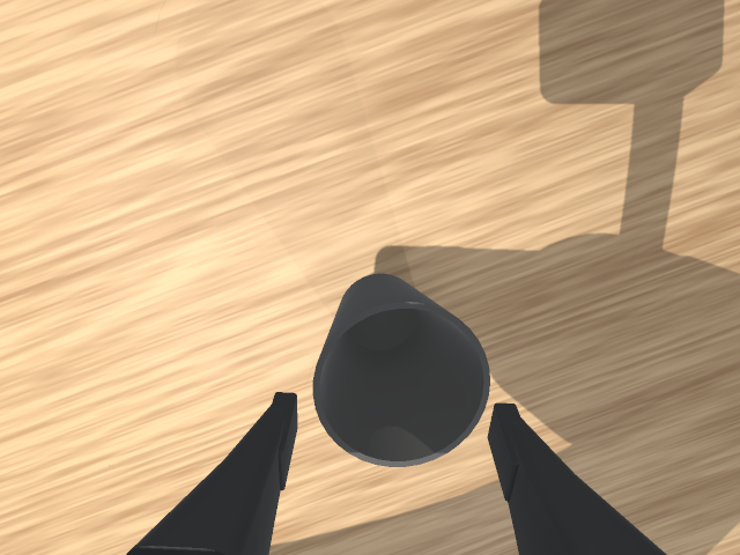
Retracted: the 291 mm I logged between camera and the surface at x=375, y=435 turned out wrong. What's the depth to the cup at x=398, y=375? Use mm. 286 mm.
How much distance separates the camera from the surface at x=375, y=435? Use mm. 231 mm.
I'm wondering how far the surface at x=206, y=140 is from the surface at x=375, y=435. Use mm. 197 mm.
